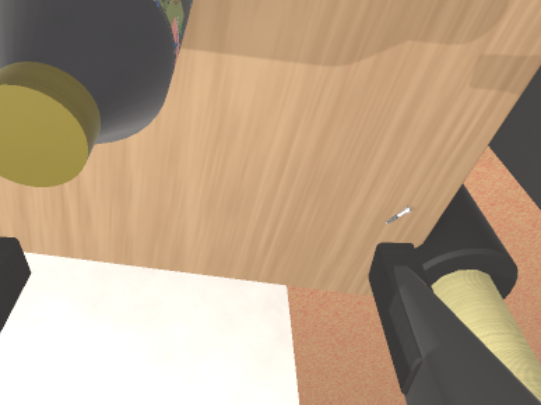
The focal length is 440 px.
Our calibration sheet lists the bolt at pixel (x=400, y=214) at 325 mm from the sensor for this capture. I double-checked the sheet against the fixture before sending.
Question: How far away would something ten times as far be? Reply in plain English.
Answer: Going by the figure you gave, it's 3250 mm.

